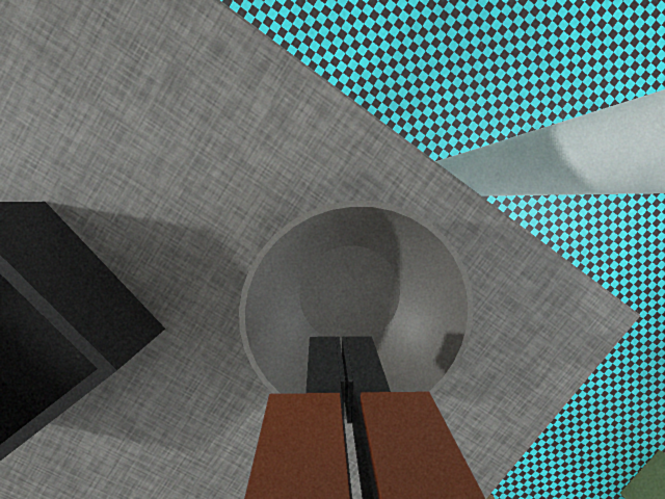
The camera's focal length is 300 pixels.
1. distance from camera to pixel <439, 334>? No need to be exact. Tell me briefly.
It's about 18 centimeters away.
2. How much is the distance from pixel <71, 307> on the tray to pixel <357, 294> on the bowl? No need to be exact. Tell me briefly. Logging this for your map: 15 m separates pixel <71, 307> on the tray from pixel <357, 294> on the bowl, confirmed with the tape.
15 m can't be right. It looks like about 15 centimeters.
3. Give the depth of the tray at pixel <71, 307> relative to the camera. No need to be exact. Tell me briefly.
About 15 centimeters.
